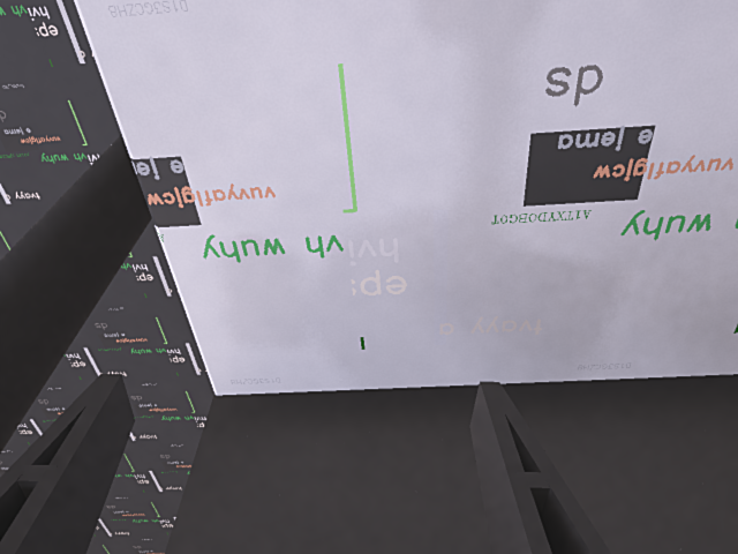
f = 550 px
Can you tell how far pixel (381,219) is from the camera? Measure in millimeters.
206
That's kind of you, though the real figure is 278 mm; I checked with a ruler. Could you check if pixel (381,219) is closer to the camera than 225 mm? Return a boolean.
False
